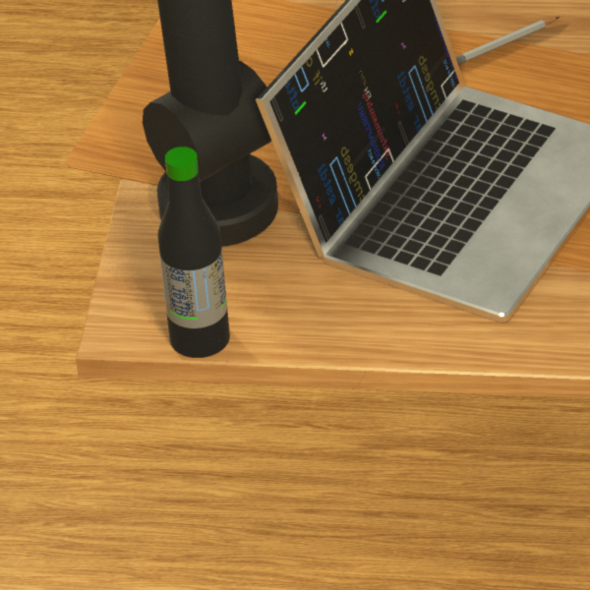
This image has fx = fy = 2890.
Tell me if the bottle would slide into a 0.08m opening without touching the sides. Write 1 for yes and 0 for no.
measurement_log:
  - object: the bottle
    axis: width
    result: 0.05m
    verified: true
1
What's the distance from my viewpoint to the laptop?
2.6m
